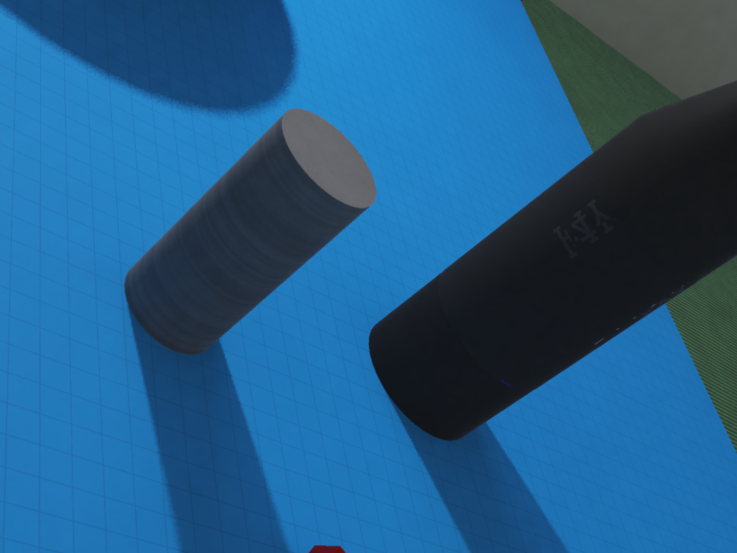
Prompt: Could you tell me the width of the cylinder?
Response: 3.8 cm

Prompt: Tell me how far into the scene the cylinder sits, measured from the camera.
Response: 34.2 cm

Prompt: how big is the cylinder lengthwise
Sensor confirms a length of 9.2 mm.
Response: 9.2 mm can't be right. It looks like about 9.2 cm.

